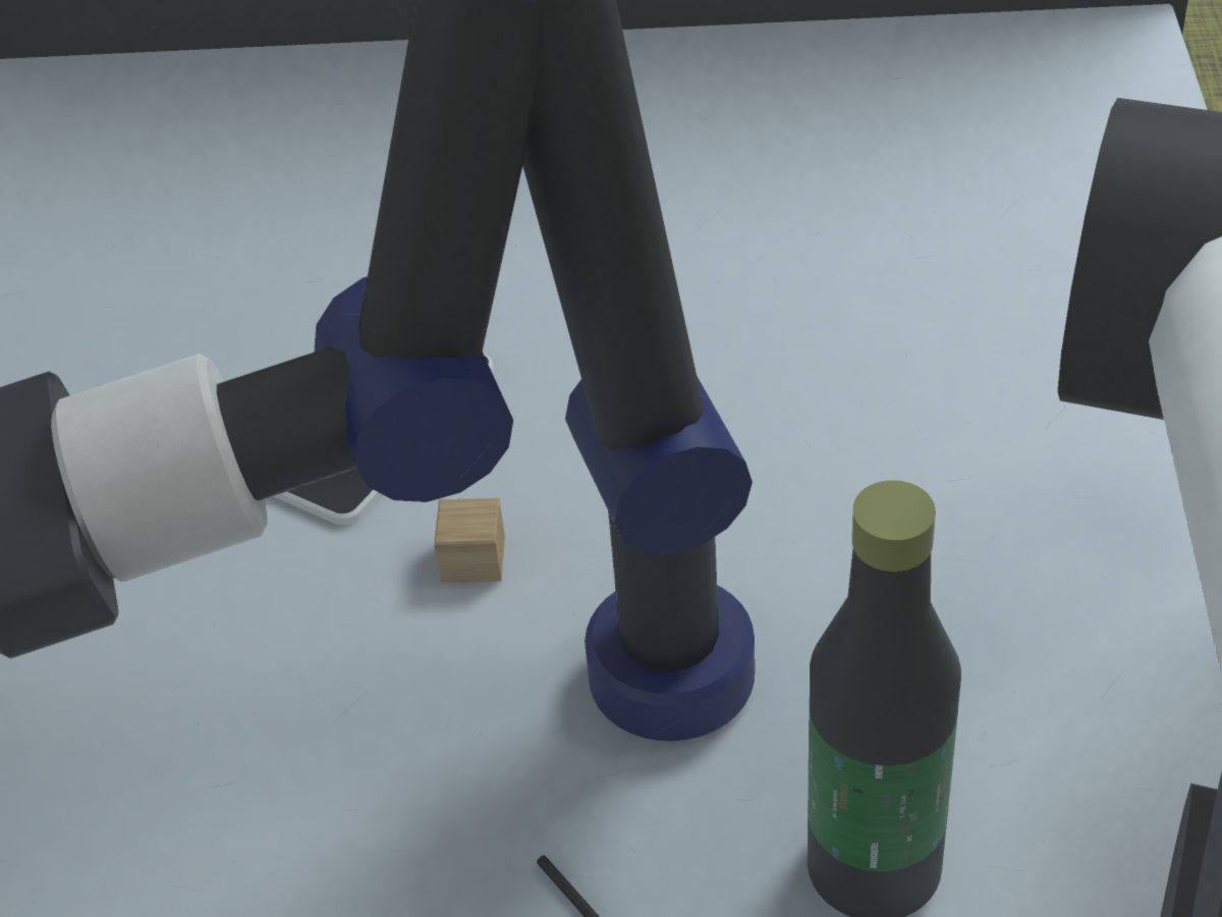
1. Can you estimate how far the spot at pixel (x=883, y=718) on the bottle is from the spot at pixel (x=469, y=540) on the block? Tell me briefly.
Estimated: 29.7 cm.
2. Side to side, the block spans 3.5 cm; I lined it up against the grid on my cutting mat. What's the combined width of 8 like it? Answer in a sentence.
That comes to 28 cm.
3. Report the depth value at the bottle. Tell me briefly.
76.8 cm.
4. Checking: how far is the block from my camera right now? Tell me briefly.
99.9 cm.
